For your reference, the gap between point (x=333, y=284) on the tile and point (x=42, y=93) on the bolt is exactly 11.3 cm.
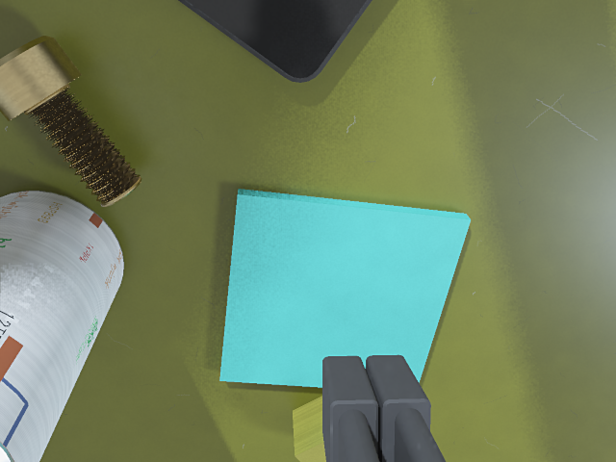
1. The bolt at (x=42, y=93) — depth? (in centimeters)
14.1 cm
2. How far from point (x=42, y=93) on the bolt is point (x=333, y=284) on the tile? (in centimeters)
11.3 cm
